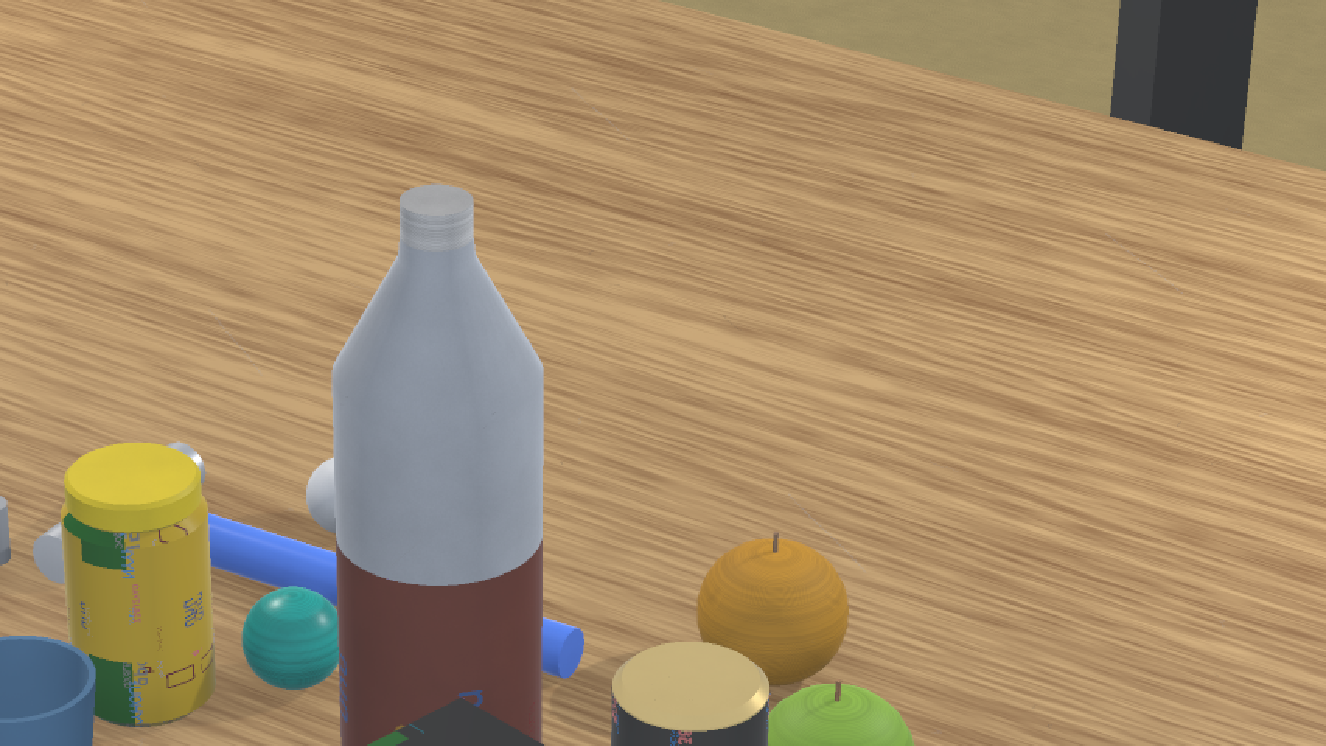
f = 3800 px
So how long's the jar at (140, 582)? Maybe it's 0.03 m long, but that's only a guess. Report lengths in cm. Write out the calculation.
Distance ≈ 174.8 cm
Edge pixels: (130, 443), (146, 727)
Apparent size = √((146 - 130)² + (727 - 443)²) = 284 px
Physical size = distance × apparent size / focal length = 174.8 × 284 / 3800 = 13.1 cm
